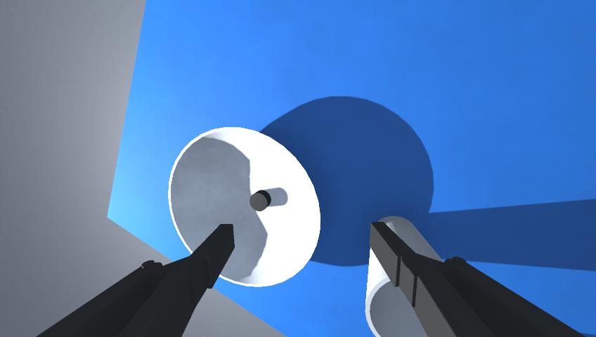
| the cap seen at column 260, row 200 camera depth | 25.9 cm. |
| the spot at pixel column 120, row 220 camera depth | 35.6 cm. |
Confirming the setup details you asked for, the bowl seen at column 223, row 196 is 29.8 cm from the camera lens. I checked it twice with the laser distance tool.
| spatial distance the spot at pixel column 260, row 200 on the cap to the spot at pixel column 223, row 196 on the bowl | 6.2 cm. |
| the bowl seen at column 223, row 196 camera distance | 29.8 cm. |
